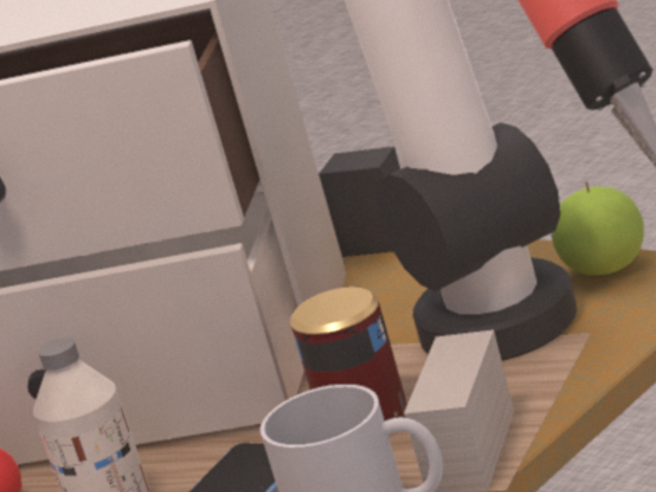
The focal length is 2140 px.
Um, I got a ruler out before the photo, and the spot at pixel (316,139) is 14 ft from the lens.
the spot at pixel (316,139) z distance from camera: 14 ft
